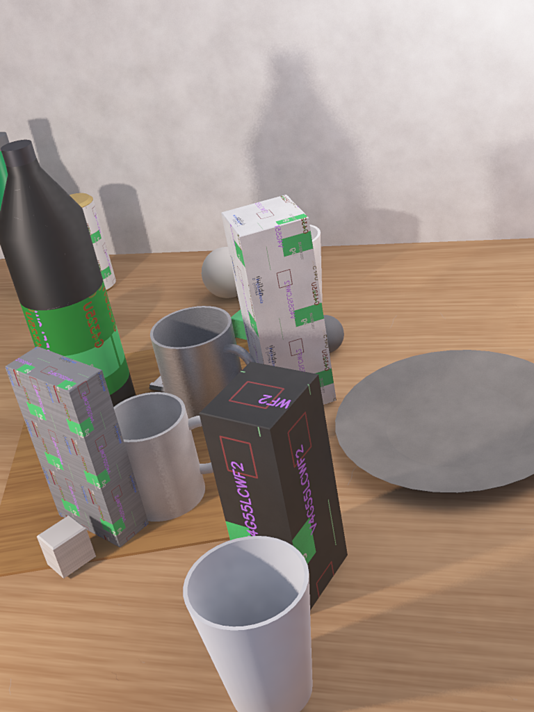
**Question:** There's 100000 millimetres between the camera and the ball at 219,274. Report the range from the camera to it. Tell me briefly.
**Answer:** I think there's been a mix-up: it looks like 1201 millimetres, not 100000 millimetres.

